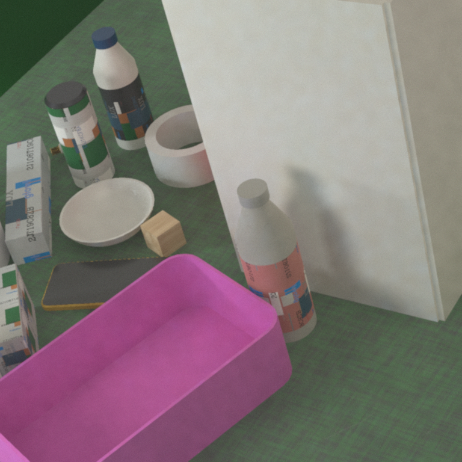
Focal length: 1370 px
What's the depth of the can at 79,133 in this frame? 1.65m
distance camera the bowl 1.66m
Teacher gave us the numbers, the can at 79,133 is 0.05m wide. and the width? 0.05m
